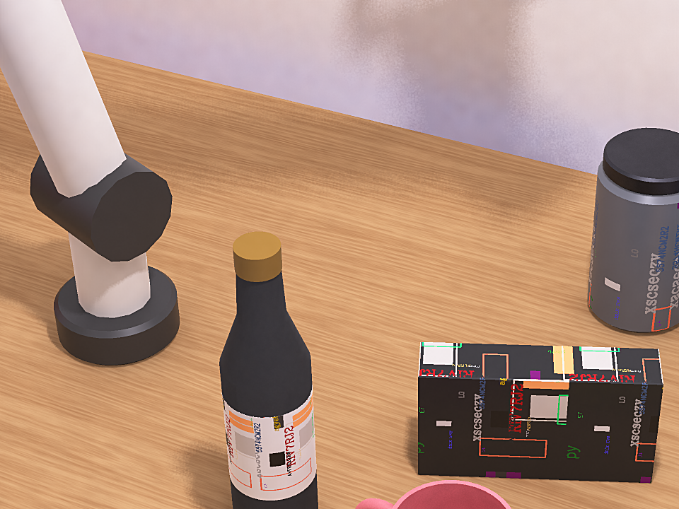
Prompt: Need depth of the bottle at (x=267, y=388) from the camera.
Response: 101.5cm

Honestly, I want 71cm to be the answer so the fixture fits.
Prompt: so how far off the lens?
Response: 101.5cm

